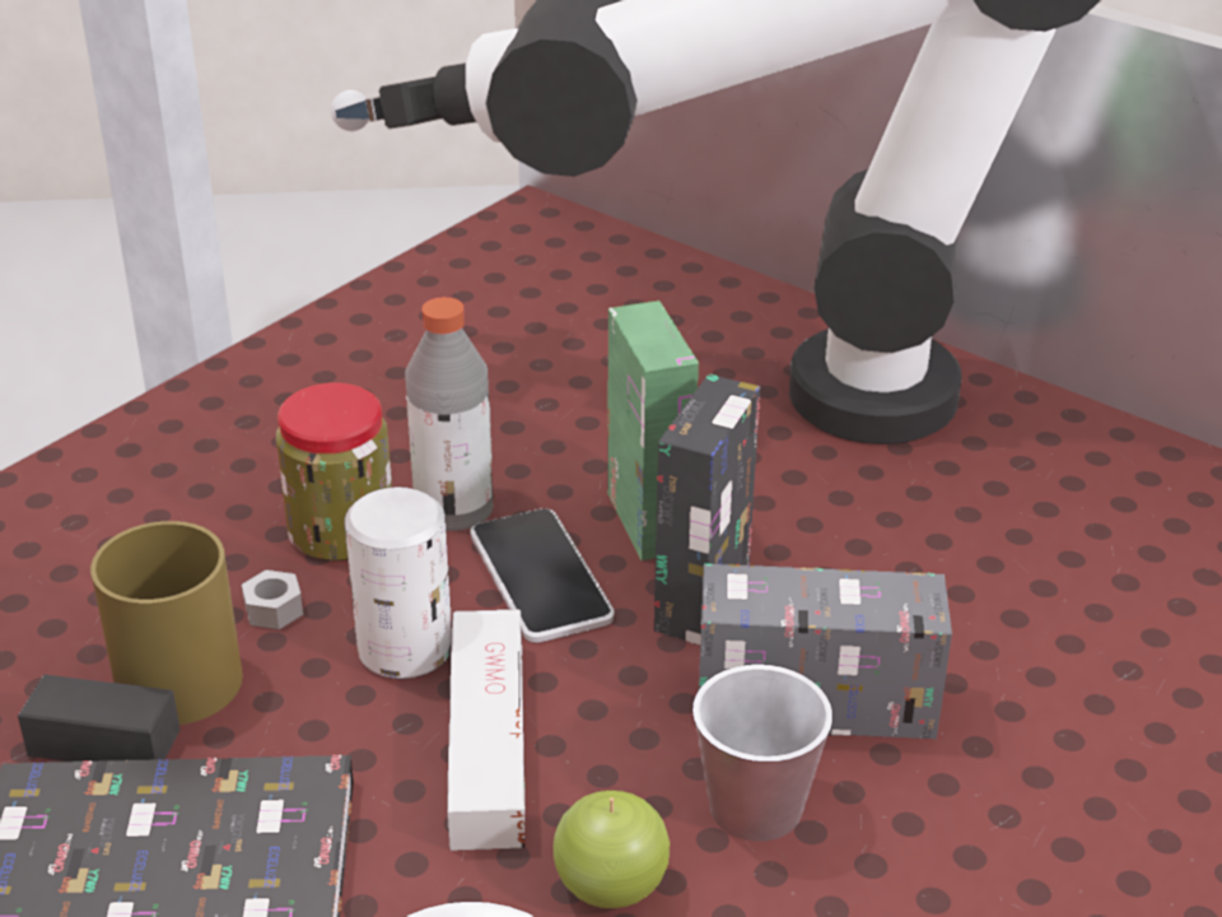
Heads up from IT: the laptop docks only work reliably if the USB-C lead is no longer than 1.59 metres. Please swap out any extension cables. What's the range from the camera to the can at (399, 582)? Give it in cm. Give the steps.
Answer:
Actual size ≈ 13.4 cm
Opposite edges: (392, 488), (406, 678)
Size in pixels = √((406 − 392)² + (678 − 488)²) = 191 px
Focal length ≈ 1830 px
Distance from the camera = focal length × actual size / size in pixels = 1830 × 13.4 / 191 = 128.4 cm
